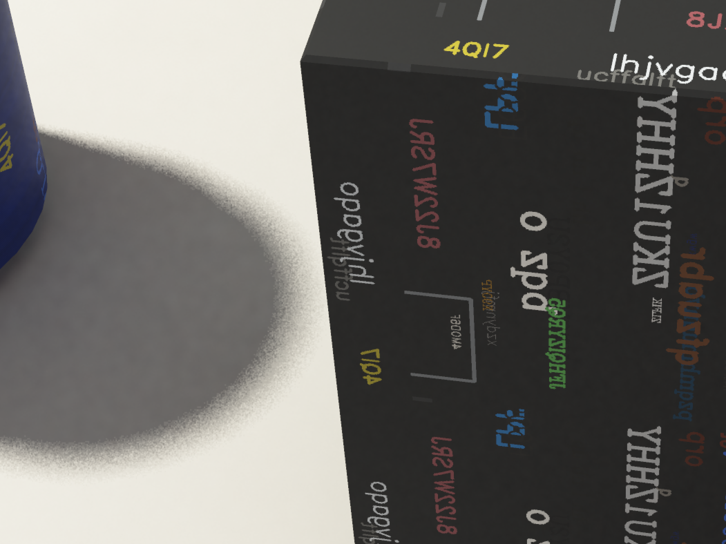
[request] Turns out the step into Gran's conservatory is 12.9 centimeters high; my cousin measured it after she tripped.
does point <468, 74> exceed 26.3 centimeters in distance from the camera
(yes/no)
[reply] Yes.
